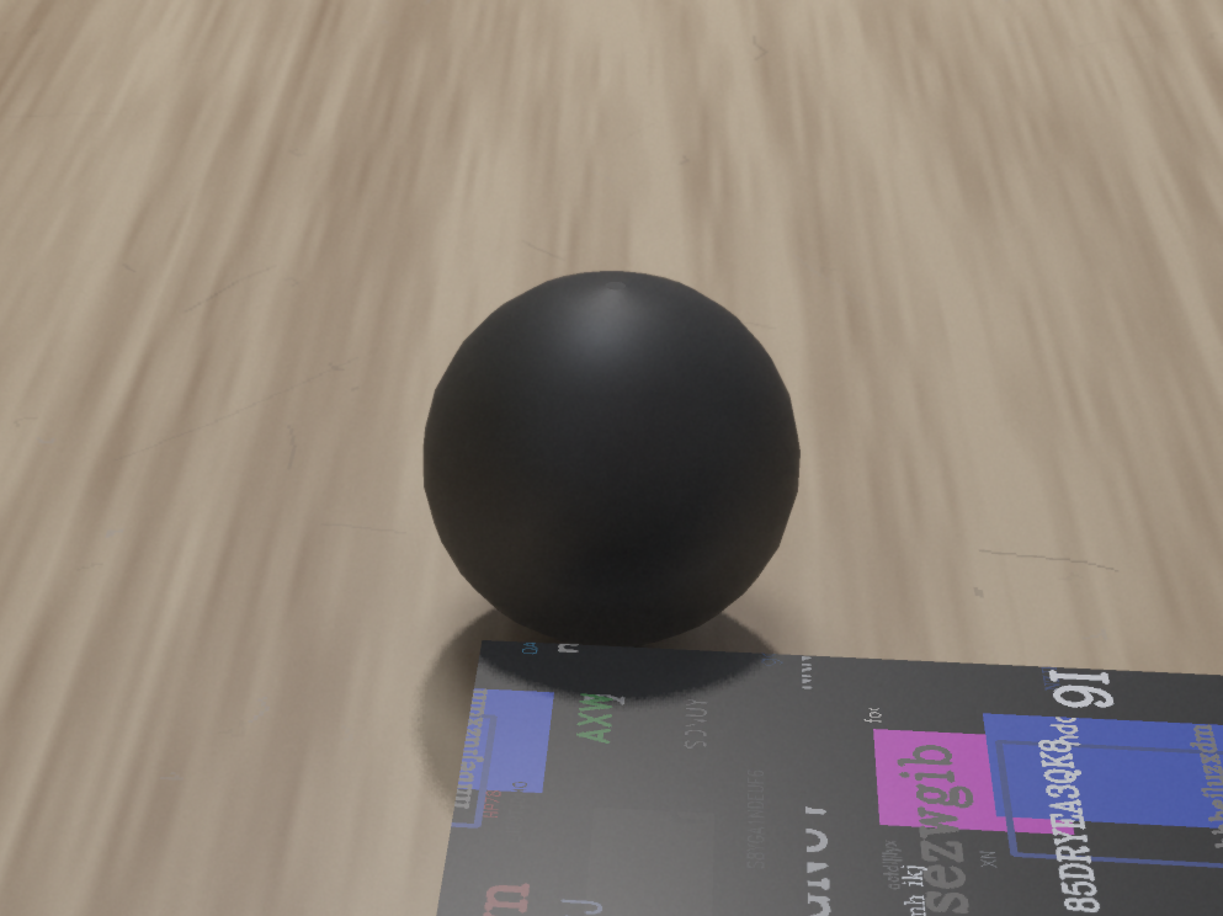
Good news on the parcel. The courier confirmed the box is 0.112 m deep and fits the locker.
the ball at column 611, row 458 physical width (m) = 0.042
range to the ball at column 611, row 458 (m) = 0.301
